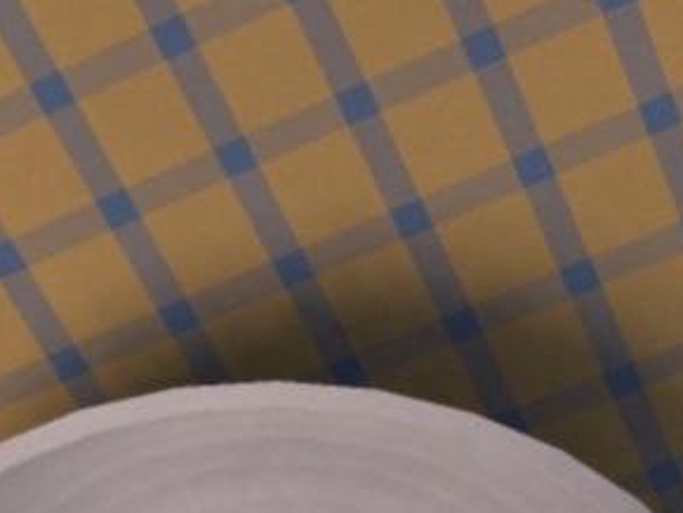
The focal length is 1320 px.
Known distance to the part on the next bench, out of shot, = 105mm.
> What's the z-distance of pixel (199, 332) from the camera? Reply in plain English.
Along the camera's viewing axis, pixel (199, 332) is 166mm out.
